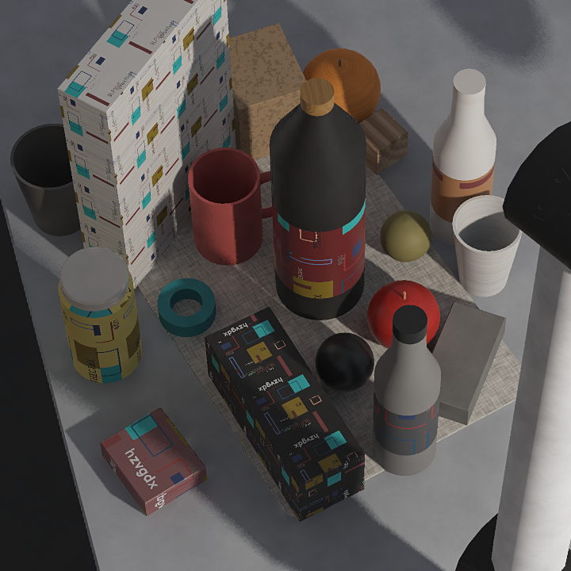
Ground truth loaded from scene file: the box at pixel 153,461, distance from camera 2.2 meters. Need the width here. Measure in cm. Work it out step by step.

Distance ≈ 220.0 cm, as given
Opposite edges: (123, 482), (184, 438)
Size in pixels = √((184 − 123)² + (482 − 438)²) = 75 px
Focal length ≈ 2360 px
Actual size = distance × size in pixels / focal length = 220.0 × 75 / 2360 = 7.0 cm
